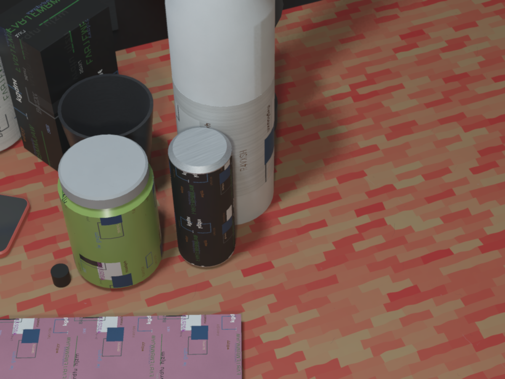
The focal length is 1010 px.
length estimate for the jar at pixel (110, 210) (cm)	13.8
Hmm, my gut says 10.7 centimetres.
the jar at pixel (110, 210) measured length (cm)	13.8
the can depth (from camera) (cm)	84
